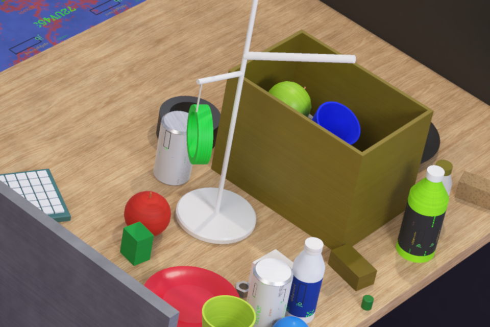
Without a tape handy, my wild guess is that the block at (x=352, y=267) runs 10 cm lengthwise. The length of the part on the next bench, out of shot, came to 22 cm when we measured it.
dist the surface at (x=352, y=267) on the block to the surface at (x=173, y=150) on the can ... 38 cm
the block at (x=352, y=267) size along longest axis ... 9 cm
